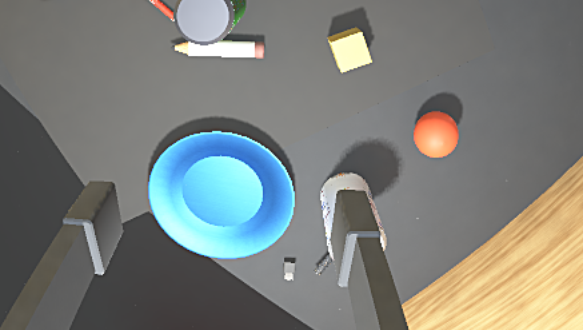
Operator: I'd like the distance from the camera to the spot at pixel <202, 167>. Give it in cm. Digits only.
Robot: 54.1
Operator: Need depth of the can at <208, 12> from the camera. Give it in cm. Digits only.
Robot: 33.2
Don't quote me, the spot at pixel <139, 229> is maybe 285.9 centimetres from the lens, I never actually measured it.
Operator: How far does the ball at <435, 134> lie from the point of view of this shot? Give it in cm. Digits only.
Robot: 47.3
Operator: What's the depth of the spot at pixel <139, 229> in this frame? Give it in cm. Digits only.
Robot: 132.1
